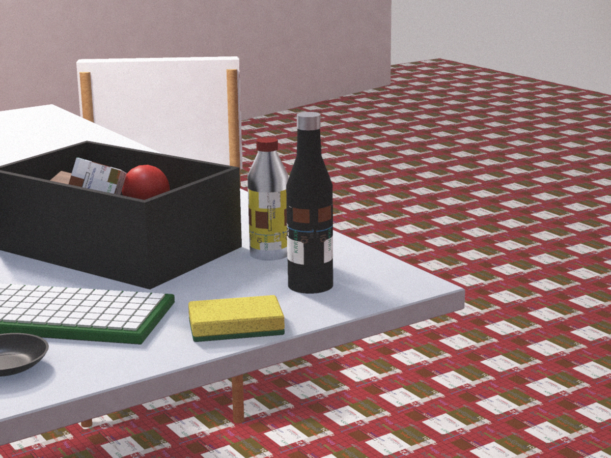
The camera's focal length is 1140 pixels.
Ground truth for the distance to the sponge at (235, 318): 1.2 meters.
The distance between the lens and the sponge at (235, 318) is 1.2 meters.
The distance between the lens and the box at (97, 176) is 1.41 meters.
